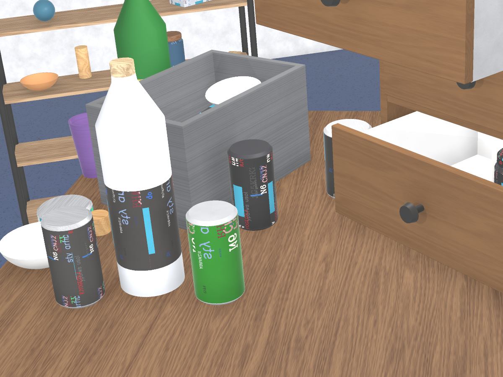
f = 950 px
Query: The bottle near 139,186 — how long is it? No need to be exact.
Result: 12 in
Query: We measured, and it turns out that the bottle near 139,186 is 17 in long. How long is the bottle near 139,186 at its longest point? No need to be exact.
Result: 17 in
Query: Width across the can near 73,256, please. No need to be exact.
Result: 4 in
